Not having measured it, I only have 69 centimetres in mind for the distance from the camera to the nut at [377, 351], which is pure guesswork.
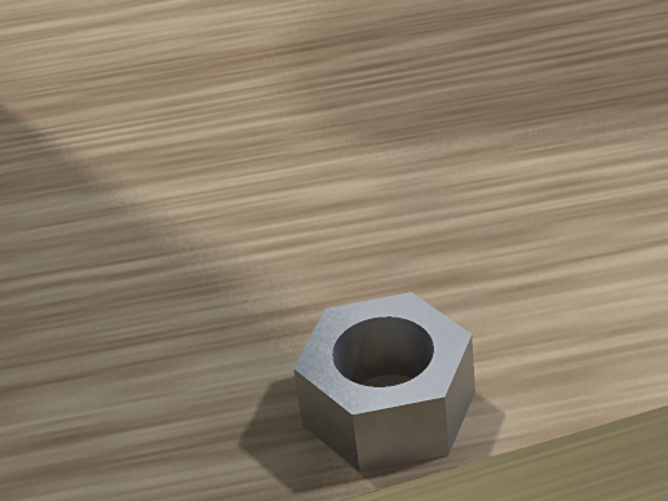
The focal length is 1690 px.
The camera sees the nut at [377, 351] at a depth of 29 centimetres.
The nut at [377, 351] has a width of 3 centimetres.
